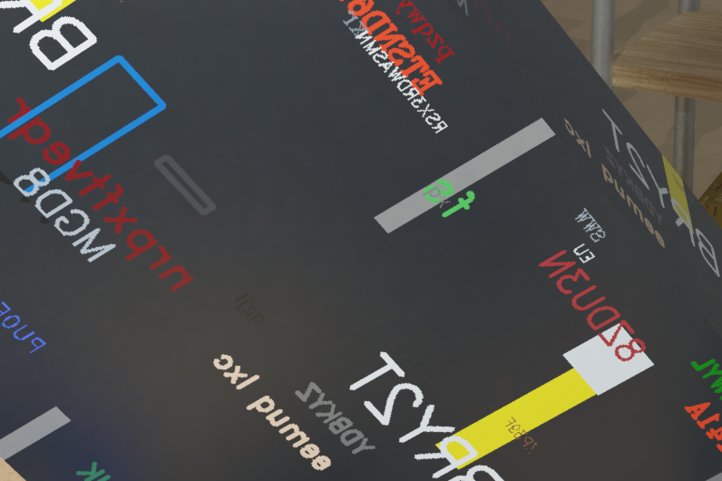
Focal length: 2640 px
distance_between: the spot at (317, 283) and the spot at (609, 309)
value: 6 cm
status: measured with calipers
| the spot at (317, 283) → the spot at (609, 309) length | 6 cm. |
